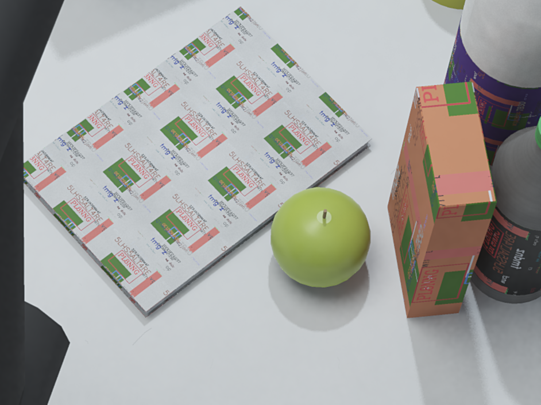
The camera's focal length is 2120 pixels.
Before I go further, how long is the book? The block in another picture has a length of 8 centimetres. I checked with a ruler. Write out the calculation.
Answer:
Depth: about 154.8 cm
Endpoints: (79, 244), (305, 71)
Apparent span = sqrt((305 - 79)^2 + (244 - 71)^2) = 285 px
Physical span = depth * apparent span / focal length = 154.8 * 285 / 2120 = 20.8 cm
